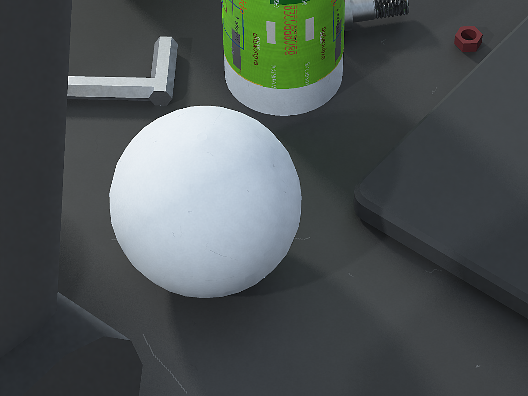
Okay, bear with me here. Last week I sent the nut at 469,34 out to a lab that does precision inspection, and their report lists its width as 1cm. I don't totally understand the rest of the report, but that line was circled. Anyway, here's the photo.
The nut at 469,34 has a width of 1cm.
